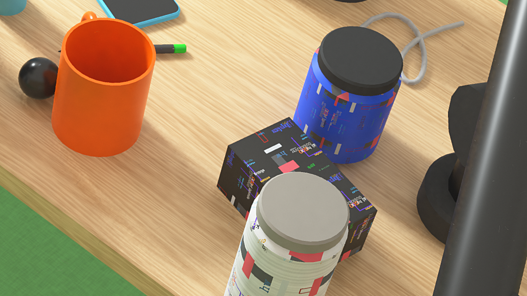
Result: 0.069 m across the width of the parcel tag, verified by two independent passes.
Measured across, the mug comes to 0.08 m.
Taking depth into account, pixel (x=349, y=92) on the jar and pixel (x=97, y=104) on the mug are 0.23 m apart.
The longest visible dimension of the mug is 0.13 m.
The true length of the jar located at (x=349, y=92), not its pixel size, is 0.12 m.
